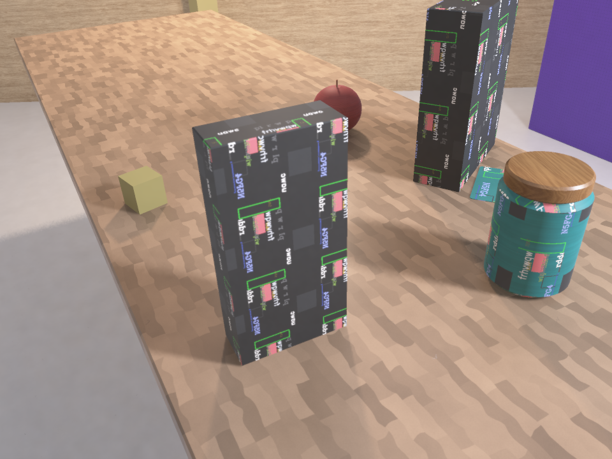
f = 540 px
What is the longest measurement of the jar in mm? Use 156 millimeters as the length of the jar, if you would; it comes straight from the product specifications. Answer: 156 millimeters
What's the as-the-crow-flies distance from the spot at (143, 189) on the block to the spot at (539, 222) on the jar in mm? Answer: Approx. 517 millimeters
